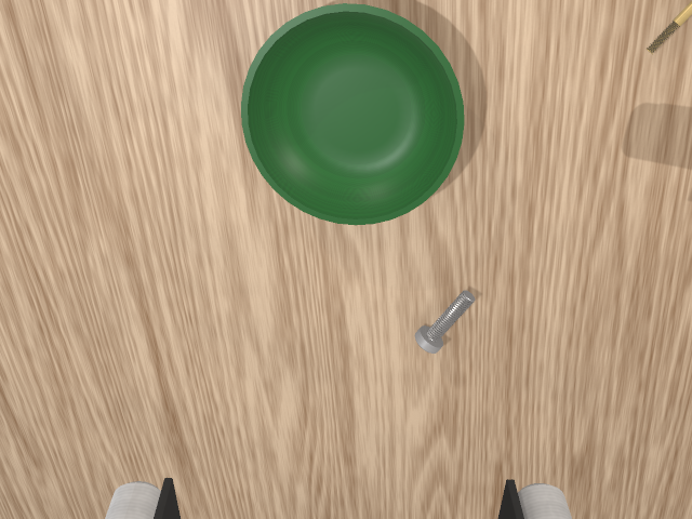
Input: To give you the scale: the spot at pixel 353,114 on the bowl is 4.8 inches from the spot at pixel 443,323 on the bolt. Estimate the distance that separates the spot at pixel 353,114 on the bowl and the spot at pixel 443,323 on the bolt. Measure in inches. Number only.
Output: 4.8
